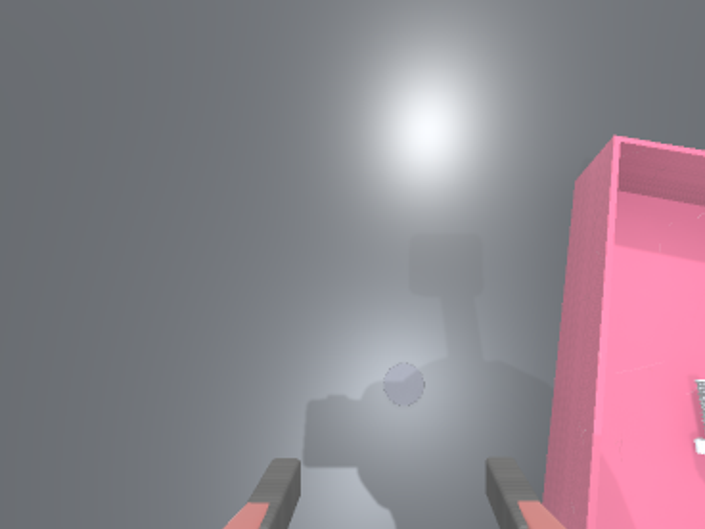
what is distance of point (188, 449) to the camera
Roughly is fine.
20 cm.
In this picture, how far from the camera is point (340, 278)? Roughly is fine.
22 cm.
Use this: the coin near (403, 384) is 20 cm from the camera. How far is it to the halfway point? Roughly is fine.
10 cm.
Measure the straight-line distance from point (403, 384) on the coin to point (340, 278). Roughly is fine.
7 cm.
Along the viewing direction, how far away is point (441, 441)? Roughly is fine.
19 cm.
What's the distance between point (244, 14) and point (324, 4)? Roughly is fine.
6 cm.
